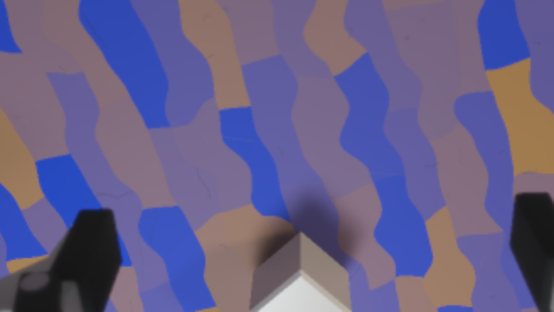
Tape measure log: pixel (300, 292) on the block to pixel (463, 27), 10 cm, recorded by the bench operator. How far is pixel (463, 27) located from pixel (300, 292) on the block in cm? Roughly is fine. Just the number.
10
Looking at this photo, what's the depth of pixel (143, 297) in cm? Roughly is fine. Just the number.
26
